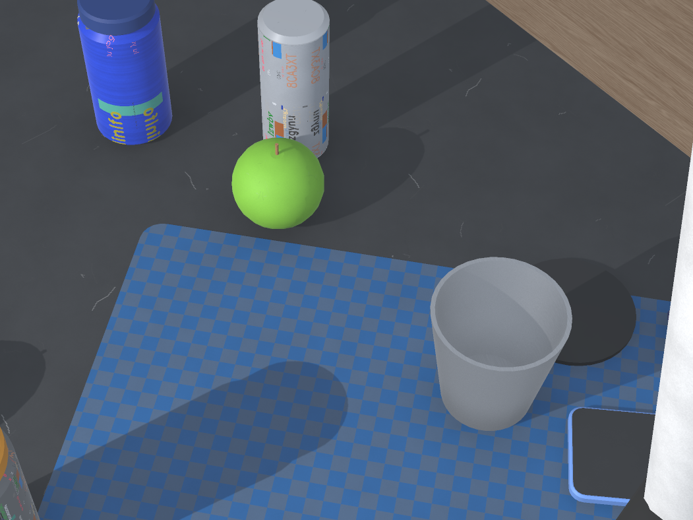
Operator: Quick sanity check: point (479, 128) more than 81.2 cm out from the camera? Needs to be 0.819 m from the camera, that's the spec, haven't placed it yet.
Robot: yes
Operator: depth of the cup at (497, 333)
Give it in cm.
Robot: 89 cm
